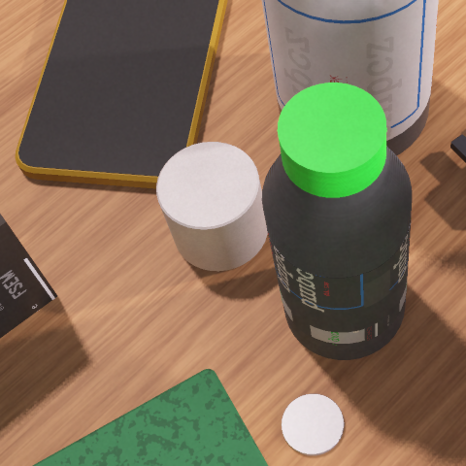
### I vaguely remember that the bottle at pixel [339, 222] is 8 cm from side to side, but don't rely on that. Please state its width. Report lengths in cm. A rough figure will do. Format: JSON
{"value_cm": 4}

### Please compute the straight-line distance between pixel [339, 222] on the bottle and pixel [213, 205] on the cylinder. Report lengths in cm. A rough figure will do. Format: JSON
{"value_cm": 9}

